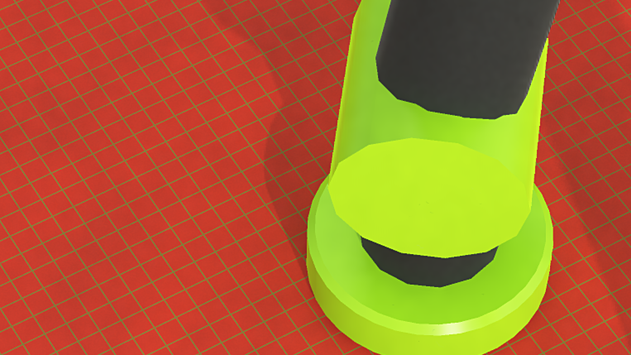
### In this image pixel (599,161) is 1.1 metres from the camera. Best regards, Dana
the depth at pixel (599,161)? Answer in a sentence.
Pixel (599,161) is at a depth of 1.1 metres.

